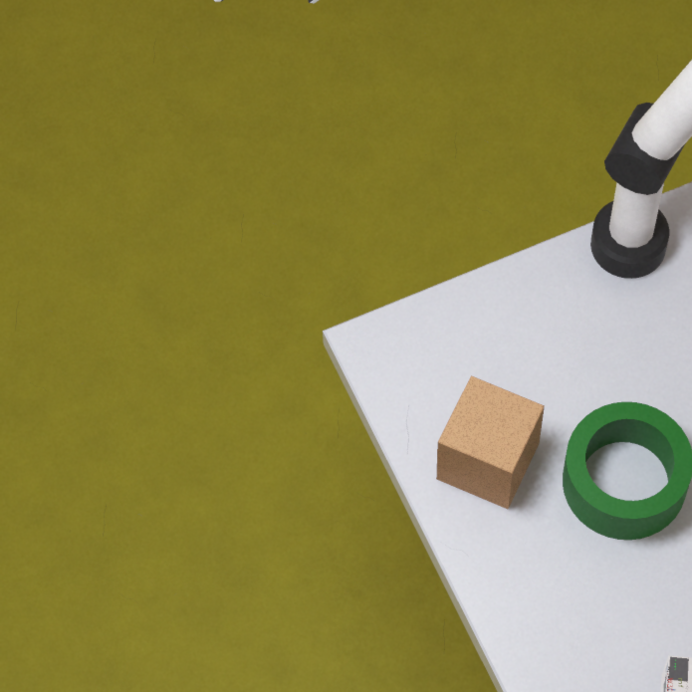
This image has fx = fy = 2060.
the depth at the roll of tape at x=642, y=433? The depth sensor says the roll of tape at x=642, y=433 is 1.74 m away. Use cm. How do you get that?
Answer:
Distance ~ 174.0 cm (given)
No estimate is needed, so the answer is 174.0 cm.
